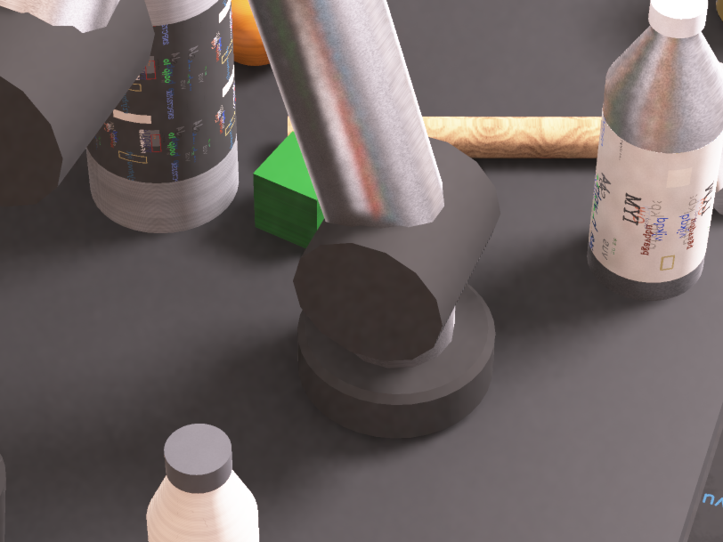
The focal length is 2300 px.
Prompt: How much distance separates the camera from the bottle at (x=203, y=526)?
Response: ~103.9 cm

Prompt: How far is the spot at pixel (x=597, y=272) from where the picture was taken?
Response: ~131.7 cm

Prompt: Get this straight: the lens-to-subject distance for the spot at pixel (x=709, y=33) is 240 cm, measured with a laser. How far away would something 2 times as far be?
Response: 480 cm

